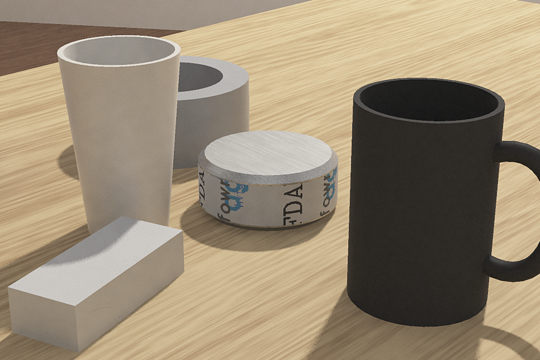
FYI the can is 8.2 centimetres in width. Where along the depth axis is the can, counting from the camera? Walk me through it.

Physical size ≈ 8.2 cm, as given
Endpoints: (198, 180), (337, 180)
Size in the image = 337 − 198 = 139 px
Focal length ≈ 1020 px
Distance from the camera = focal length × physical size ÷ size in the image = 1020 × 8.2 ÷ 139 = 60.2 cm
